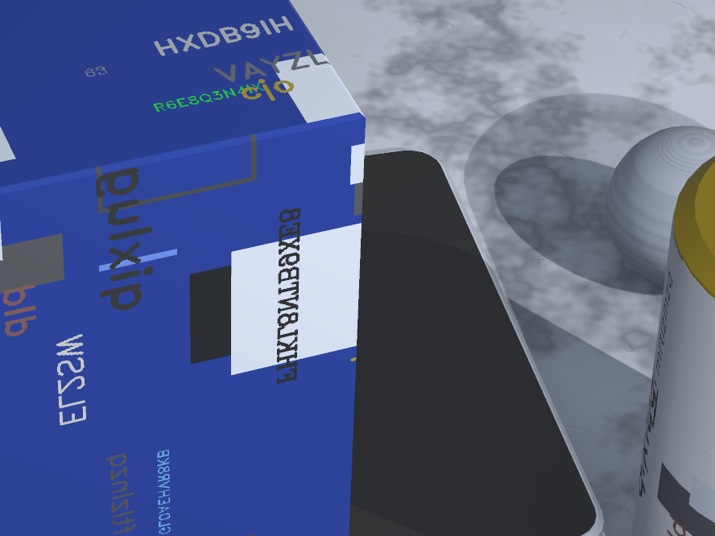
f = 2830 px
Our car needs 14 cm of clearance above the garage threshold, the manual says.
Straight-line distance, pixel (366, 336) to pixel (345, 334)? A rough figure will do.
About 23 cm.

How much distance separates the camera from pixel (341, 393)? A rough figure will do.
About 50 cm.

